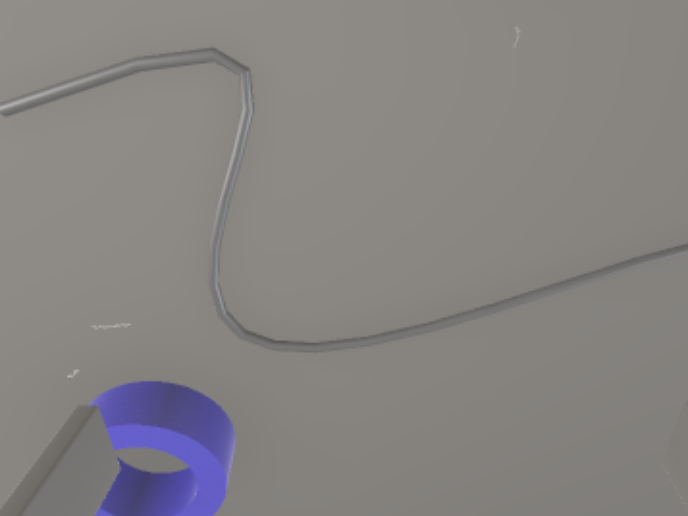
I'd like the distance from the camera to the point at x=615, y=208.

15 centimeters

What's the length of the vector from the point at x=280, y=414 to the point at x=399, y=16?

13 centimeters

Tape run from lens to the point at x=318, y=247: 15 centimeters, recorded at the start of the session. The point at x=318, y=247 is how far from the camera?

15 centimeters

